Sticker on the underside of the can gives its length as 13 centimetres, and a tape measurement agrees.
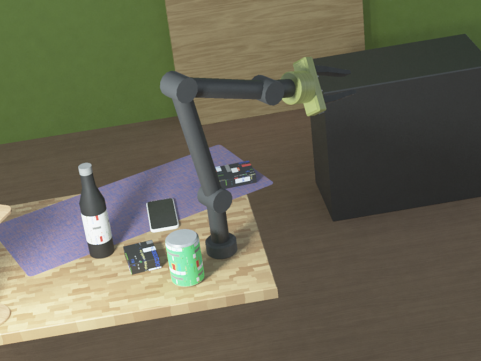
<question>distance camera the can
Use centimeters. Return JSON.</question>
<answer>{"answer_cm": 251}</answer>
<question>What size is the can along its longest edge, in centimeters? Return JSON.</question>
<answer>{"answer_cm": 13}</answer>
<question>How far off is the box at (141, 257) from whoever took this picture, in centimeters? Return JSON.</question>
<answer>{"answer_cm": 264}</answer>
